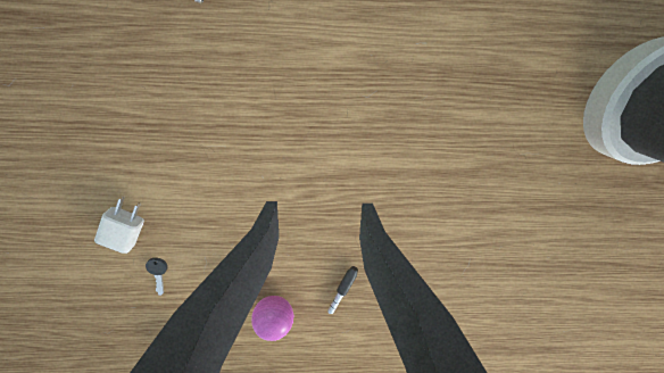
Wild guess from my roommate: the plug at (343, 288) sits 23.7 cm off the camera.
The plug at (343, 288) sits 29.2 cm from the camera.
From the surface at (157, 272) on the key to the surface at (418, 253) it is 24.6 cm.
